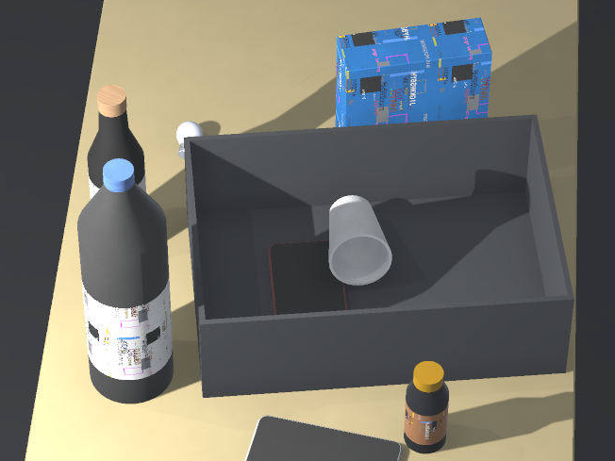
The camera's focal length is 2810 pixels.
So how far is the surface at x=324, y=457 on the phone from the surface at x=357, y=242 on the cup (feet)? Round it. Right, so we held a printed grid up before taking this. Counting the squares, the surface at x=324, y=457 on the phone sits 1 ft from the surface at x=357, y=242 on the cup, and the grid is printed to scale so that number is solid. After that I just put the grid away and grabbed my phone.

The stated value is 1 ft.

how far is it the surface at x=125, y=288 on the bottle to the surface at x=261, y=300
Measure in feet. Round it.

I get 1 ft.

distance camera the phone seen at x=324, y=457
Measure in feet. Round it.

10 ft.

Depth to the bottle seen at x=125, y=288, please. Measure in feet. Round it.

10 ft.

